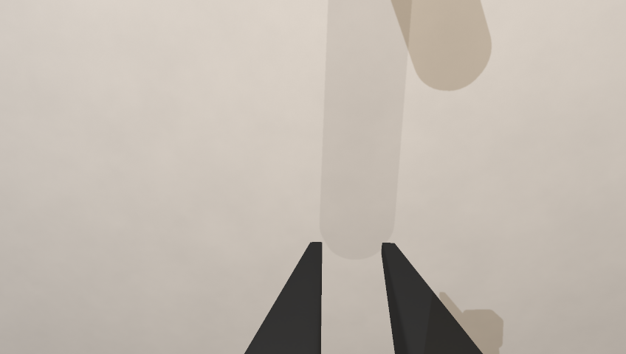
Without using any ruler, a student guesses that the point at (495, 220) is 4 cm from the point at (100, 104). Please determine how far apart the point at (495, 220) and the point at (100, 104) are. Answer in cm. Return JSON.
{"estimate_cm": 36.4}
